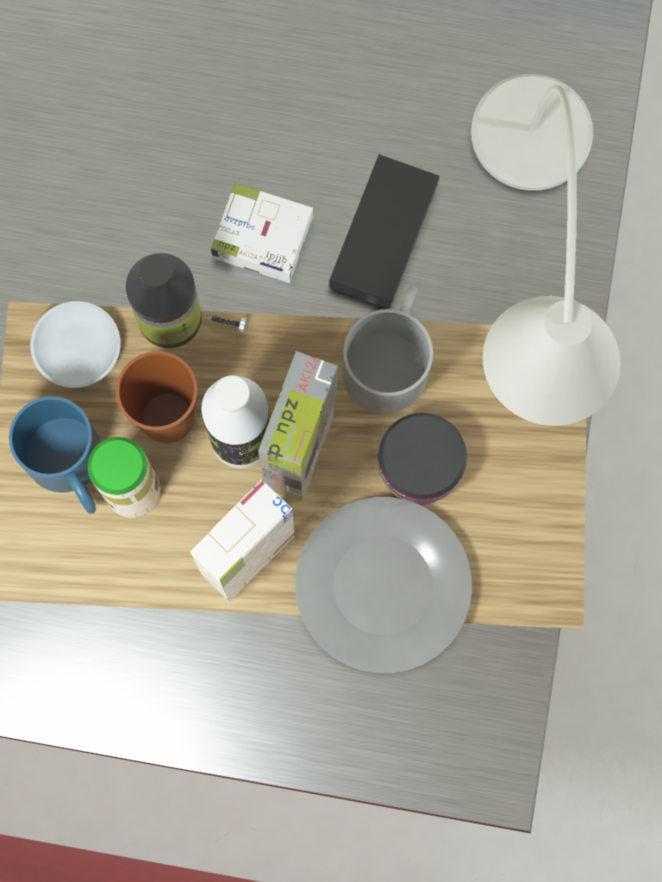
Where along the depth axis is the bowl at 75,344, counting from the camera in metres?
1.56 metres
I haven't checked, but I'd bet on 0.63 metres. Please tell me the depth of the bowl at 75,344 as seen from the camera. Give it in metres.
1.56 metres
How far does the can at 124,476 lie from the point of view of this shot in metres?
1.4 metres
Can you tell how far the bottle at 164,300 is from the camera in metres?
1.45 metres
